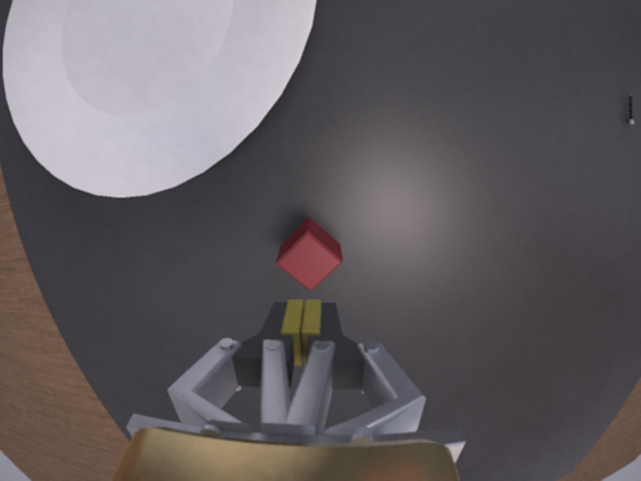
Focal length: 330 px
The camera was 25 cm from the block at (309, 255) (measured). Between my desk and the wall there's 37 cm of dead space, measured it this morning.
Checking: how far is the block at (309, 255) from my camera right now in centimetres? It's 25 centimetres away.
